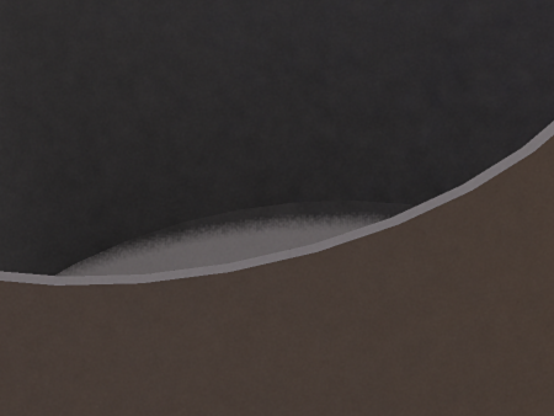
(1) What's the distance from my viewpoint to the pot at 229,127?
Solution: 714 mm.
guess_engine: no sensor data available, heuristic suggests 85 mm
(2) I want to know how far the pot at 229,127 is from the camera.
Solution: 714 mm.
